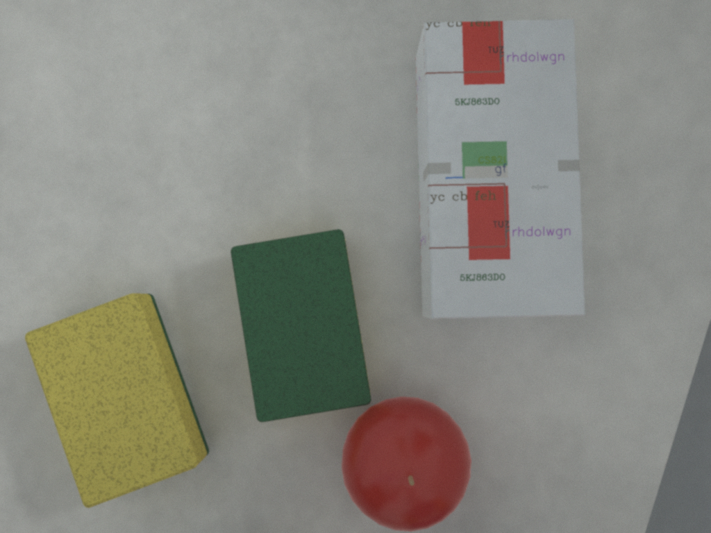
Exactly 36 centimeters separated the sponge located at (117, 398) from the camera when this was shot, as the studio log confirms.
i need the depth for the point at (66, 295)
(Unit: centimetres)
roughly 39.4 centimeters
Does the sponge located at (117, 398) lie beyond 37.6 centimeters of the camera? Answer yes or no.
no
